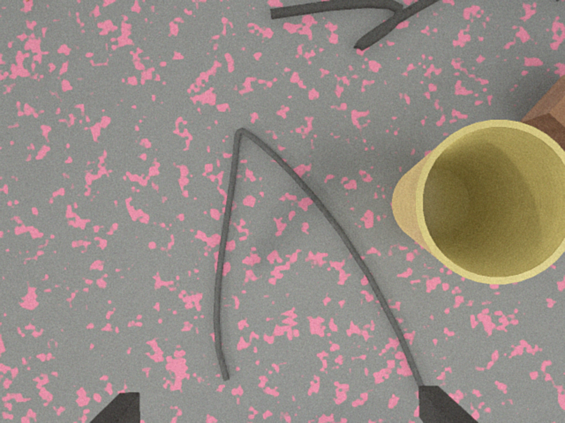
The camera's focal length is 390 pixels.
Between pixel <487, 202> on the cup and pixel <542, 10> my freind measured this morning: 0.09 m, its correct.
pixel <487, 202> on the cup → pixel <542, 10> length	0.09 m
